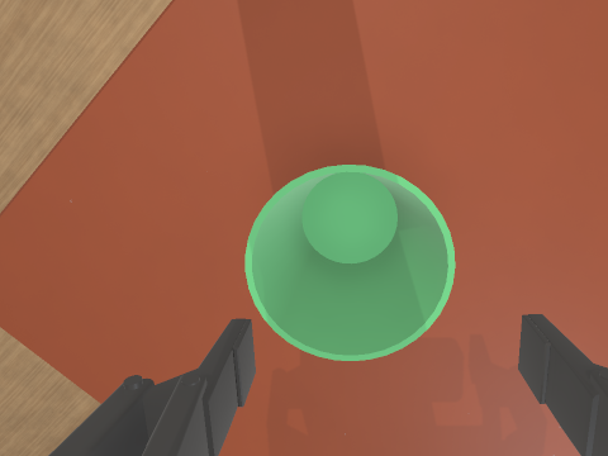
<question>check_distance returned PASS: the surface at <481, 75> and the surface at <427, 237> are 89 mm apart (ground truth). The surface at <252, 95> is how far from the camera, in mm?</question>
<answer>233 mm</answer>
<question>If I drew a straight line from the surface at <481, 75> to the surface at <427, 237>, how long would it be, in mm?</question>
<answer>89 mm</answer>
